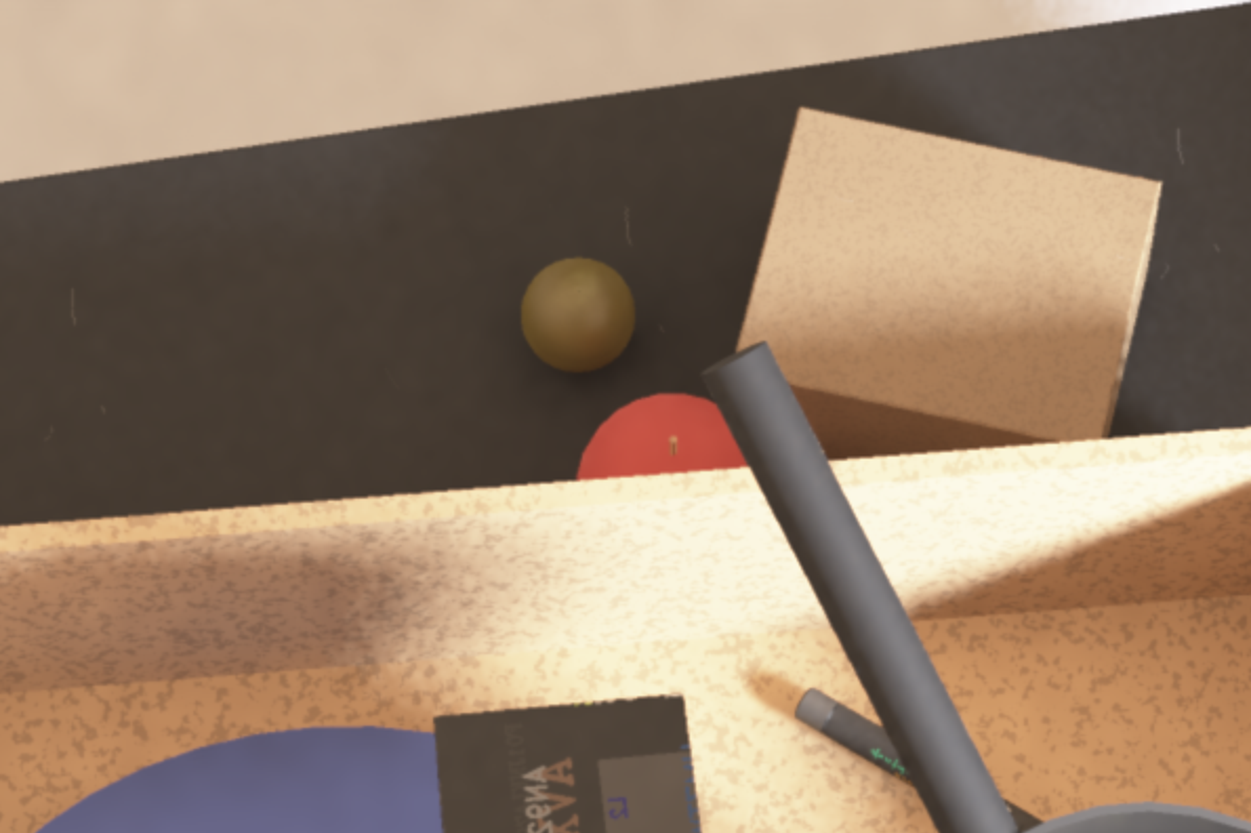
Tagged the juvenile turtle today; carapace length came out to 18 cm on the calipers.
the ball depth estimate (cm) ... 221
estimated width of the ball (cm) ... 4
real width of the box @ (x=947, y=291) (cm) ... 13
